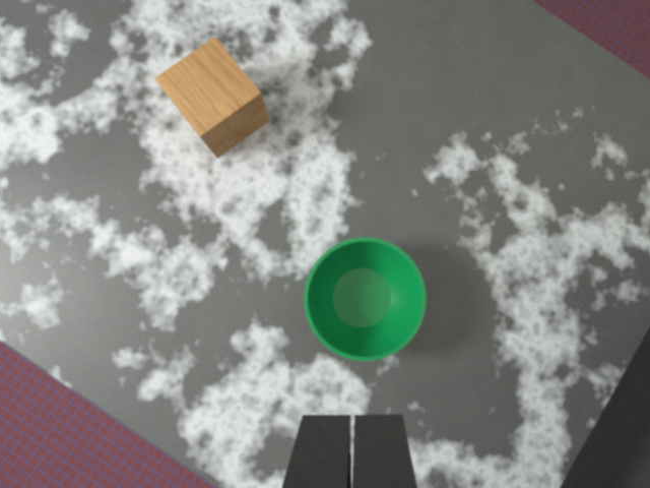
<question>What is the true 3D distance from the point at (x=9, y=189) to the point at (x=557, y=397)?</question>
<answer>Approximately 48.8cm</answer>
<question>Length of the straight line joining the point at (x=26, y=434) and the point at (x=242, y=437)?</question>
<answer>Approximately 87.8cm</answer>
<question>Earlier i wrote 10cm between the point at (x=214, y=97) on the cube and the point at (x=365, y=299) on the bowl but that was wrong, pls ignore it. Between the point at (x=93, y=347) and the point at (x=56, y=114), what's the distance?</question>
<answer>Approximately 19.7cm</answer>
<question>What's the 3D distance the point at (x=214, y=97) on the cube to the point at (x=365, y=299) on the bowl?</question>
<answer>Approximately 19.6cm</answer>
